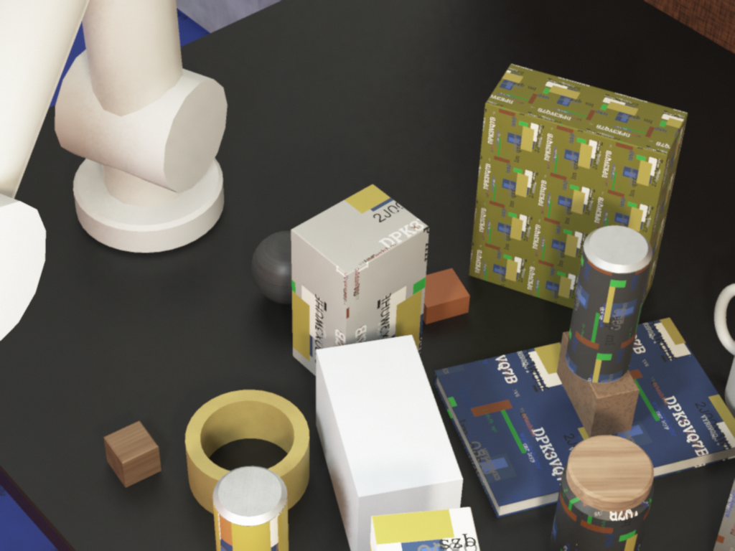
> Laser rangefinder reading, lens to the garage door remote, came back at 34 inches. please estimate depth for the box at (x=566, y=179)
Approx. 52.7 inches
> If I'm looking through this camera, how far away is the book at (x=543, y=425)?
Approx. 51.7 inches
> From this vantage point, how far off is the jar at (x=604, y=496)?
Approx. 43.9 inches
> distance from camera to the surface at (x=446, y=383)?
Approx. 53 inches
